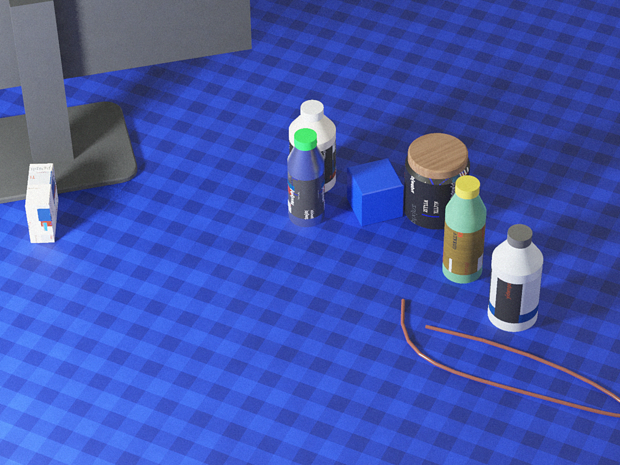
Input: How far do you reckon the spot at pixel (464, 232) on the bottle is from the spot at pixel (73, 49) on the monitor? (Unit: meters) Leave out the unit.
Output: 0.58
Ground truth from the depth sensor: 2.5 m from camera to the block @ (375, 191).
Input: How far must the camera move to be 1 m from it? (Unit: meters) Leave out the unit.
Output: 1.5
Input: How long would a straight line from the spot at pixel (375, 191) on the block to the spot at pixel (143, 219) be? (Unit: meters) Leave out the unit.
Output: 0.32
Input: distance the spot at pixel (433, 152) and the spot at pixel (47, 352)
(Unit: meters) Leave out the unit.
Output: 0.57
